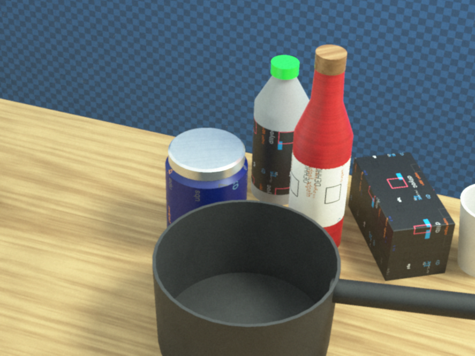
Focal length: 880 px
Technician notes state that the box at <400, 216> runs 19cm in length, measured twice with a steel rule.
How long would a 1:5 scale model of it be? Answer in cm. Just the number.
3.8
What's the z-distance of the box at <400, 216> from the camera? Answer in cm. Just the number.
116.9
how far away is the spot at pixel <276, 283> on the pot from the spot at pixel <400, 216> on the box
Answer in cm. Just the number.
18.6
